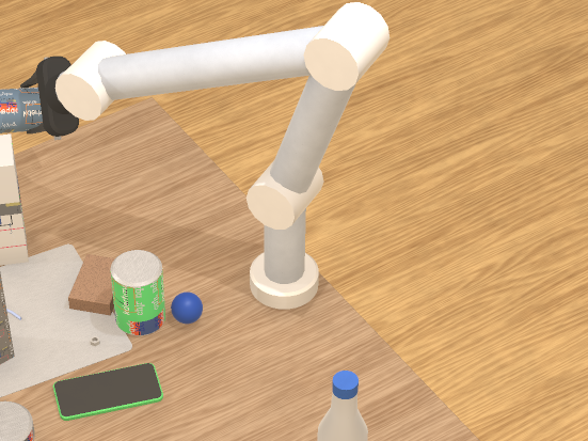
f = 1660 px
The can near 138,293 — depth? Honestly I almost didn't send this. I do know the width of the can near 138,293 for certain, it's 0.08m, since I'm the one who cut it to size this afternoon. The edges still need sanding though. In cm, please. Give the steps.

True size = 8.0 cm, as given
Edge pixels: (113, 294), (163, 290)
Size in pixels = sqrt((163 - 113)^2 + (294 - 290)^2) = 50 px
Distance from the camera = focal length * true size / size in pixels = 1660 * 8.0 / 50 = 265.6 cm
